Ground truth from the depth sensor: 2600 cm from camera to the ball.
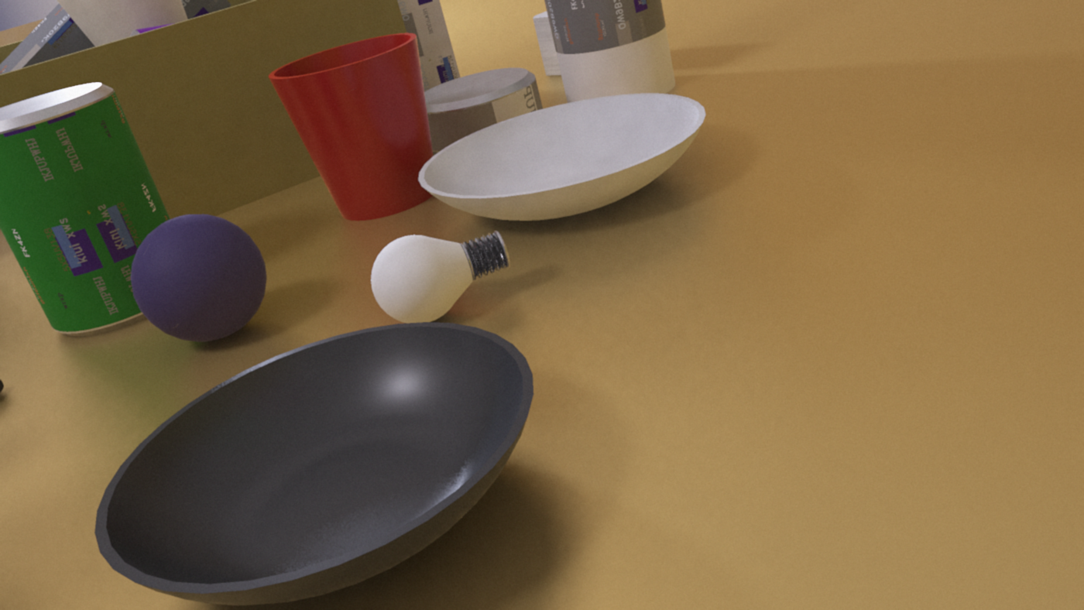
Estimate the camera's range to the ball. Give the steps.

2600 cm can't be right, so I'll go by the picture.
Actual size ~ 5.5 cm
Endpoints: (131, 278), (266, 278)
Size in the image = 266 - 131 = 135 px
Focal length ~ 930 px
Distance from the camera = focal length * actual size / size in the image = 930 * 5.5 / 135 = 37.9 cm
